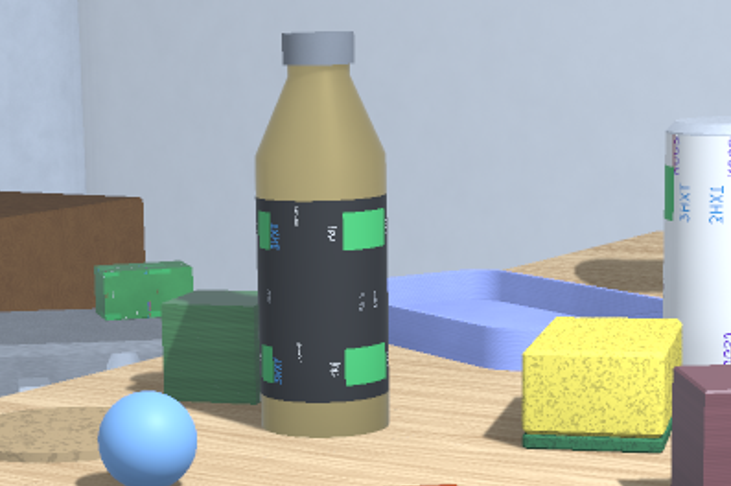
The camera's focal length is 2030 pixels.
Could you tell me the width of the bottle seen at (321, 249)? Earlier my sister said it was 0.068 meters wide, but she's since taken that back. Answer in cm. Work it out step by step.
Distance from the camera ≈ 84.9 cm
Opposite edges: (256, 235), (385, 233)
Size in the image = √((385 − 256)² + (235 − 233)²) = 129 px
Real size = distance from the camera × size in the image / focal length = 84.9 × 129 / 2030 = 5.4 cm
